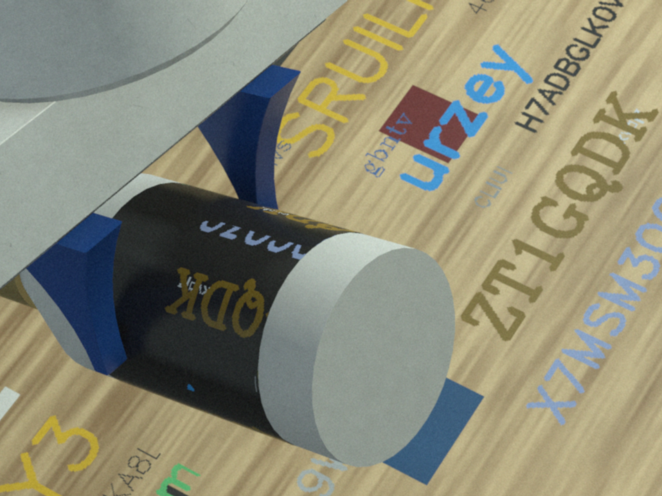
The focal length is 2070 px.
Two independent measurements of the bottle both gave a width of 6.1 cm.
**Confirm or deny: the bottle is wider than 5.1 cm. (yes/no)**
yes

